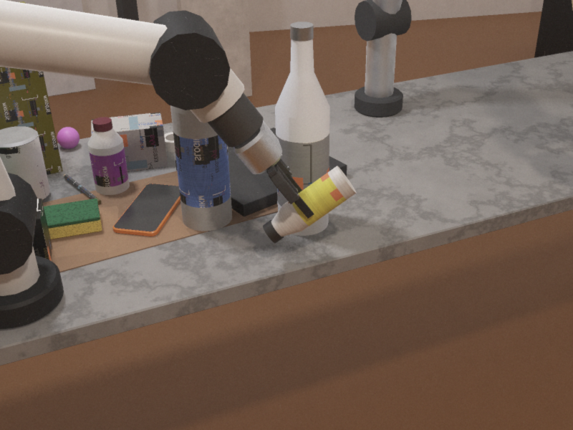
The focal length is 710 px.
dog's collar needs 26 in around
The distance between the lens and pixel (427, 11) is 166 in.
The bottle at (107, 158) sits 45 in from the camera.
